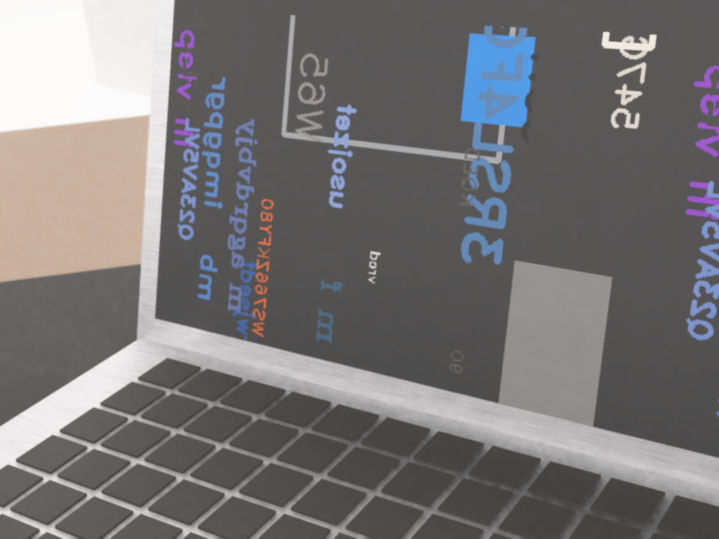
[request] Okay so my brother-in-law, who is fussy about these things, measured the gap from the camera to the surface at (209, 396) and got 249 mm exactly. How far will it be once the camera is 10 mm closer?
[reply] That comes to 239 mm.
